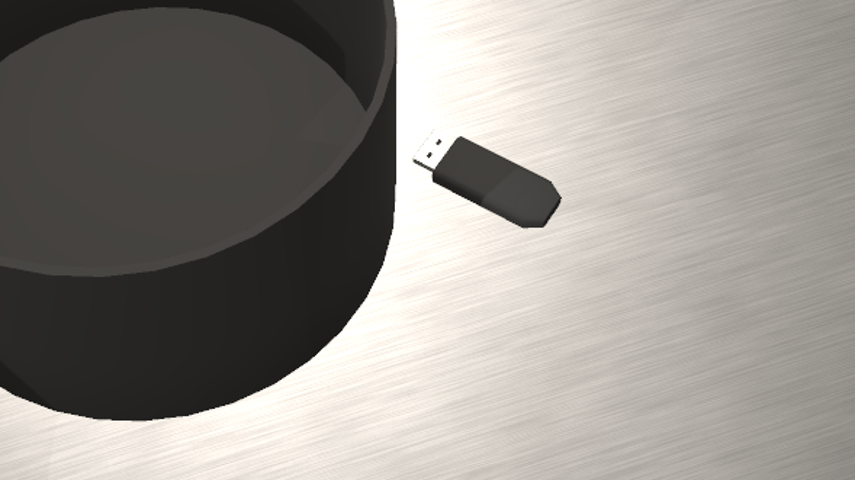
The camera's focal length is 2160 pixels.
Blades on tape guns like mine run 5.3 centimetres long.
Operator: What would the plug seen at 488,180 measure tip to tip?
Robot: 5.1 centimetres
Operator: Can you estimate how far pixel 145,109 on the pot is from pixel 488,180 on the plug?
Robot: 12.2 centimetres
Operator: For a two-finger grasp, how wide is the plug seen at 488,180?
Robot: 1.9 centimetres
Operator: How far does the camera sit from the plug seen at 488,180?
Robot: 72.8 centimetres
